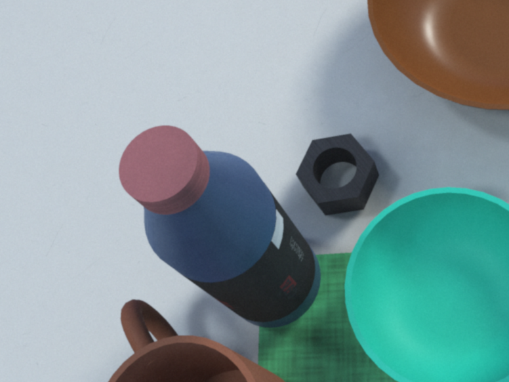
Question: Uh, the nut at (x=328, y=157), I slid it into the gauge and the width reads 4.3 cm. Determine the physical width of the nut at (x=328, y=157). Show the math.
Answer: Real span ≈ 4.3 cm (as stated)
Answer: 4.3 cm
